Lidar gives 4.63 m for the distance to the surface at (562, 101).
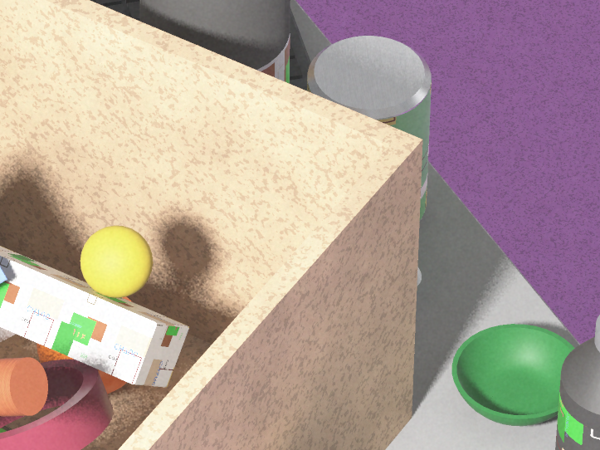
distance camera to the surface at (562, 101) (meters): 4.63
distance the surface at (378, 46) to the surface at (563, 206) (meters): 1.23
